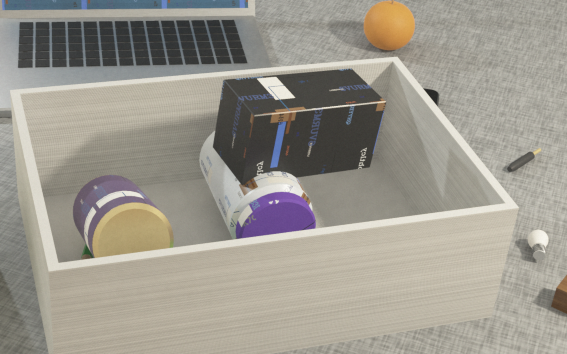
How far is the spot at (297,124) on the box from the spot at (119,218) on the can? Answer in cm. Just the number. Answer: 17.9
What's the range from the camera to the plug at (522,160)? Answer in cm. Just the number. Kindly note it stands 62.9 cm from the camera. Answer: 62.9
